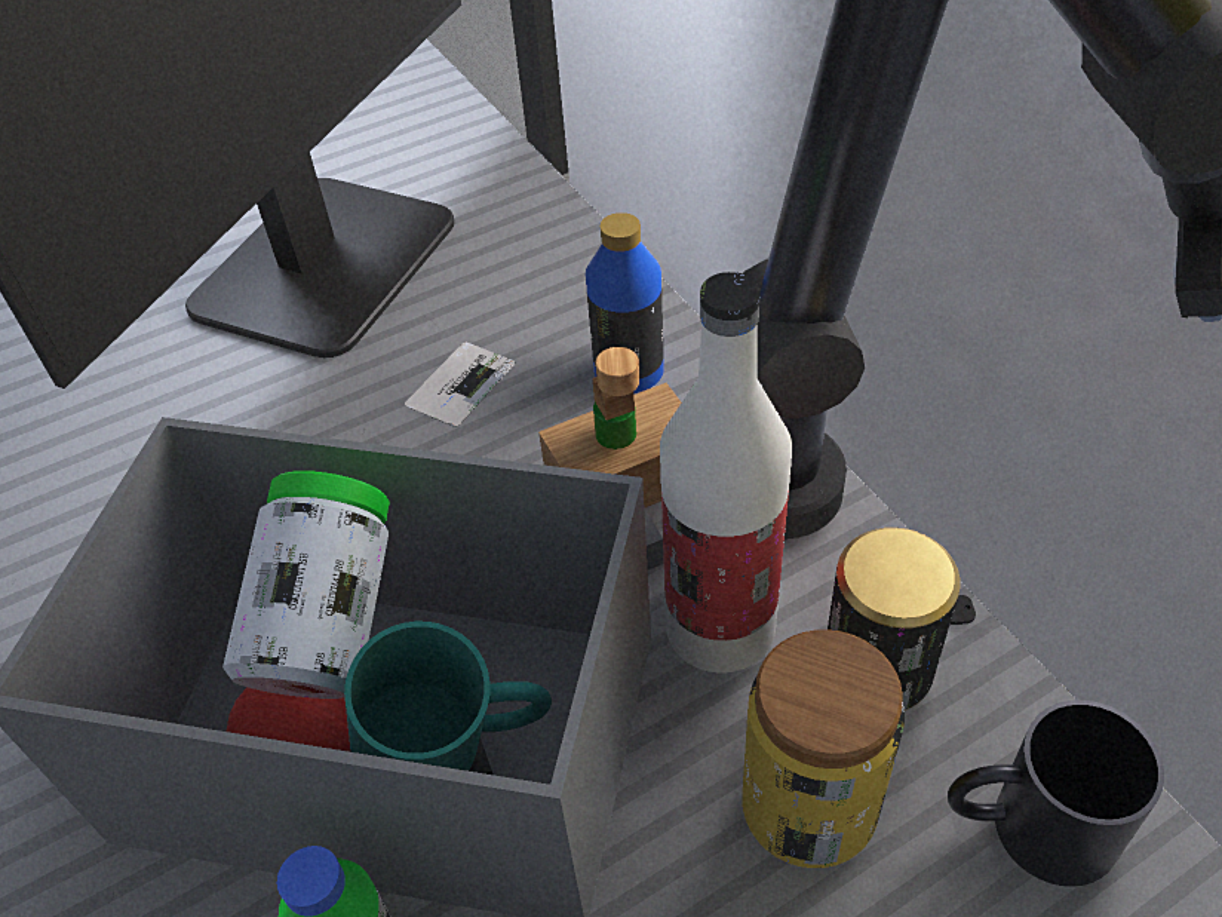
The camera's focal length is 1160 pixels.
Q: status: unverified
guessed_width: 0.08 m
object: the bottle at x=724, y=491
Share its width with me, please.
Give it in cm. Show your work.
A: Depth ≈ 65.1 cm
Opposite edges: (660, 471), (789, 471)
Span in pixels = 789 − 660 = 129 px
Actual span = depth × span in pixels / focal length = 65.1 × 129 / 1160 = 7.2 cm
